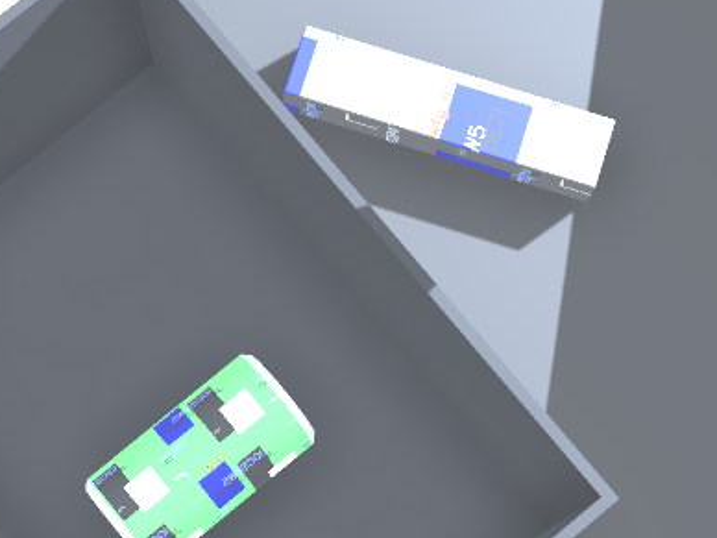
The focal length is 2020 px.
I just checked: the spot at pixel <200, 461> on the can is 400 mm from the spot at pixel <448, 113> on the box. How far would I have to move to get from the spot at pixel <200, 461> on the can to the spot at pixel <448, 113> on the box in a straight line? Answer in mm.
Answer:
400 mm.
